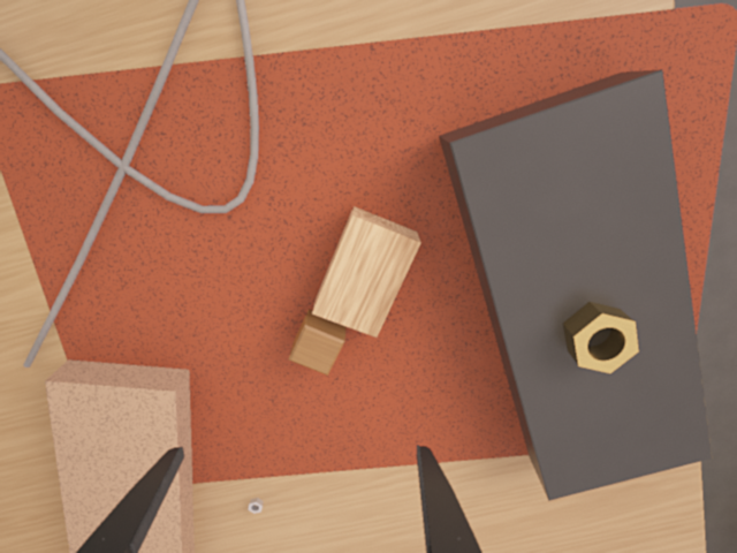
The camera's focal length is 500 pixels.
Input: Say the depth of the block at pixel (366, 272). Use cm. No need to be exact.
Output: 29 cm
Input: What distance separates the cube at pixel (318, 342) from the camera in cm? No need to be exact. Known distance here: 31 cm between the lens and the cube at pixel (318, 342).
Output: 31 cm
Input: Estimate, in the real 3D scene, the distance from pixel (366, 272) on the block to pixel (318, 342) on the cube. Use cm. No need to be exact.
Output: 5 cm
